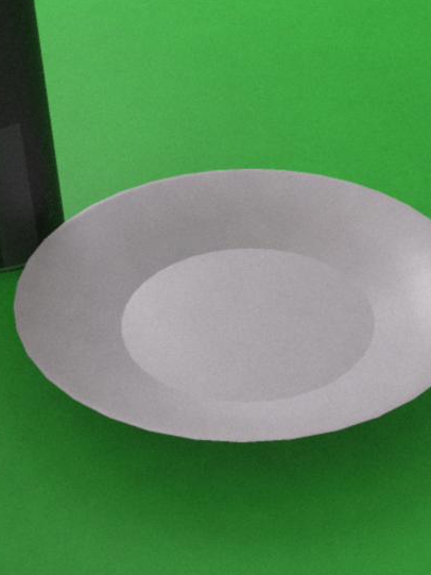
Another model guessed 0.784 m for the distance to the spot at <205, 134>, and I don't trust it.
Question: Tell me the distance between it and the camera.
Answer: Roughly 0.528 m.

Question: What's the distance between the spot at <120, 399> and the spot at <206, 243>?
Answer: Roughly 0.109 m.

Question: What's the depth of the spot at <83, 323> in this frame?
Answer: Roughly 0.389 m.

